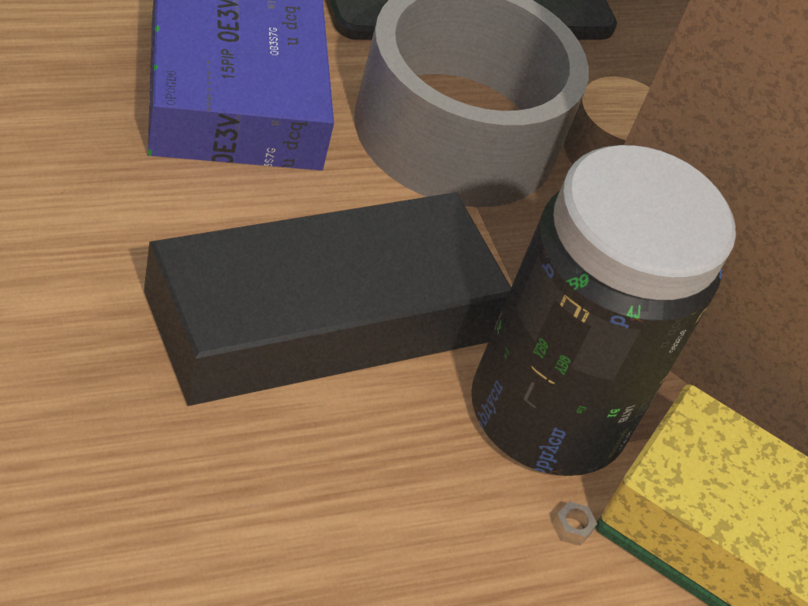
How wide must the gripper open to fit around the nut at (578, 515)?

0.013 metres

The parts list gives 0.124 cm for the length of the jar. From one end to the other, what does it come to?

I think there's been a mix-up: it looks like 0.124 metres, not 0.124 cm.

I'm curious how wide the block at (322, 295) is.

0.061 metres

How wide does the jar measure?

0.06 metres

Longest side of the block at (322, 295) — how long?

0.13 metres

